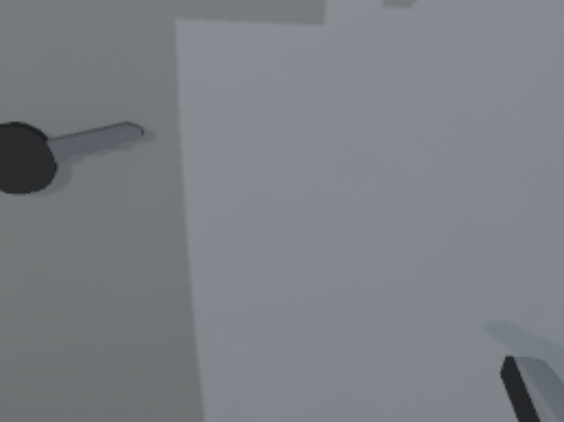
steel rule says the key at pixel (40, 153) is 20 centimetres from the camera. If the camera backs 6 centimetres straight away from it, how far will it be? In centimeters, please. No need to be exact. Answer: 26 centimetres
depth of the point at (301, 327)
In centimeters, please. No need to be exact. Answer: 25 centimetres
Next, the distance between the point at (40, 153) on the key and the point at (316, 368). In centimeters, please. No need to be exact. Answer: 12 centimetres
